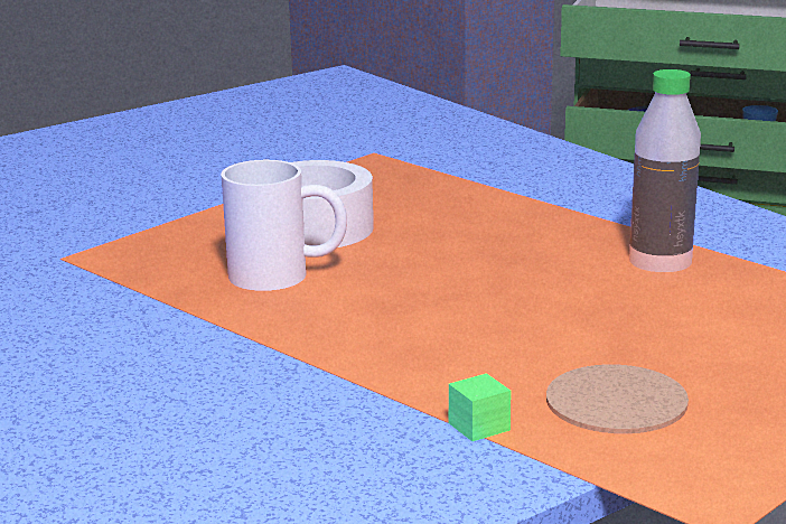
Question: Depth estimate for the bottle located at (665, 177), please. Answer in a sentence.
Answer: It's about 127.1 cm away.

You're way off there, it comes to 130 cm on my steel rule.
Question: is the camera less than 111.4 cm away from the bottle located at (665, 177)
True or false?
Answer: false

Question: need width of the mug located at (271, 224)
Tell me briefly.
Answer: 10.2 cm

